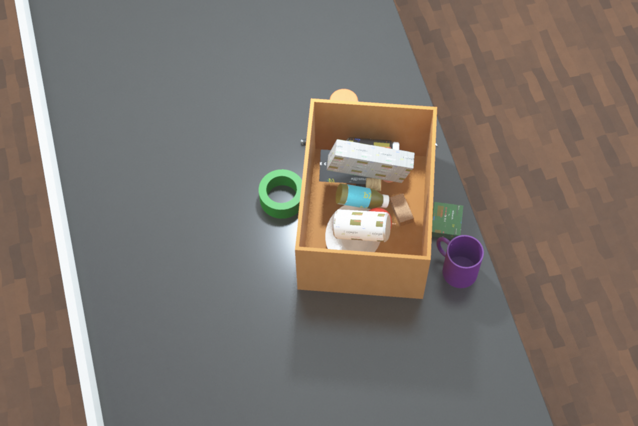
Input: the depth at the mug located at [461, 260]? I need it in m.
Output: 2.59
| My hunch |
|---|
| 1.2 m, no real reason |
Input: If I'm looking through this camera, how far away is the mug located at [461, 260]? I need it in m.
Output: 2.59
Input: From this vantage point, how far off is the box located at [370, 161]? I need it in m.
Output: 2.43
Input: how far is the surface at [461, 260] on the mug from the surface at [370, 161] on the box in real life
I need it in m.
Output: 0.37
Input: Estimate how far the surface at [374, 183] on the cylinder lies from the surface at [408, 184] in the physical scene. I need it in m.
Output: 0.2
